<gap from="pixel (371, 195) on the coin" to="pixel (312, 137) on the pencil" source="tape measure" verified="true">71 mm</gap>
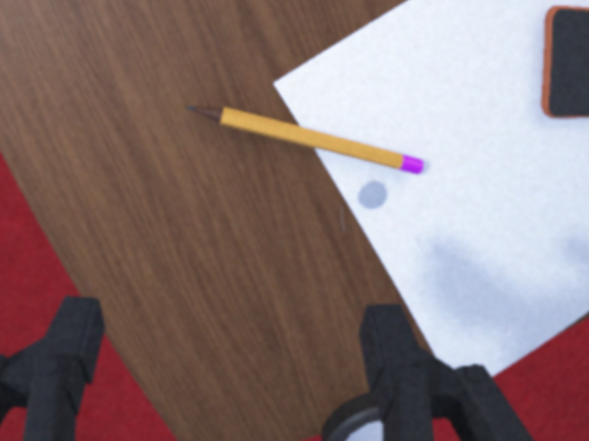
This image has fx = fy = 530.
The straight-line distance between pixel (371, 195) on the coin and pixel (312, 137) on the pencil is 71 mm.
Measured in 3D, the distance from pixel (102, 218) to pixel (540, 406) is 2271 mm.
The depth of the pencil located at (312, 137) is 370 mm.
